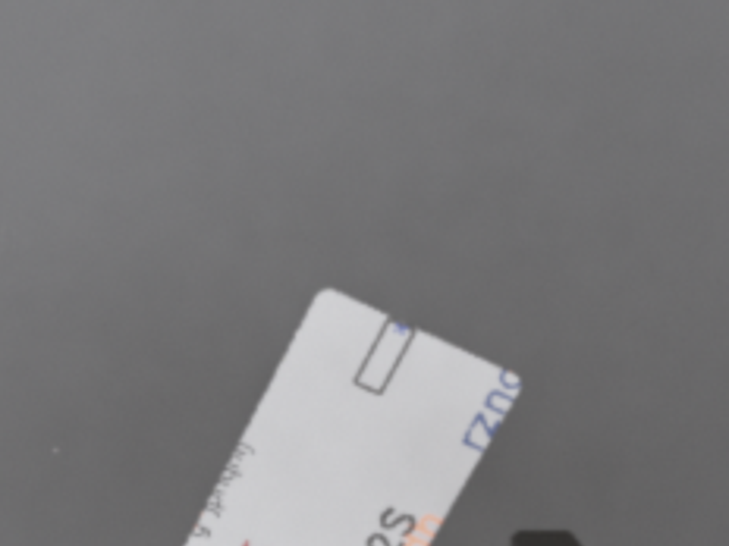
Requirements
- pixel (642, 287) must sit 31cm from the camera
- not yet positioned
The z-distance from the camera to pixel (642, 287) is 23cm.
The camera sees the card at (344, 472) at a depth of 24cm.
